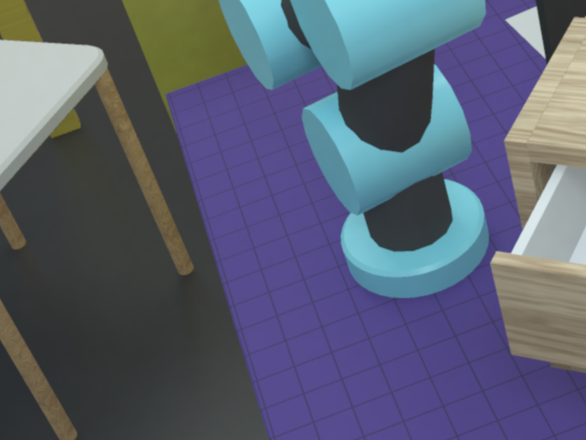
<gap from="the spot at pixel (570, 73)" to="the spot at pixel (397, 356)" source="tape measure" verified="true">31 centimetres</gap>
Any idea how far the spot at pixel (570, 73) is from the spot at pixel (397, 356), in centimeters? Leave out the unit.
31

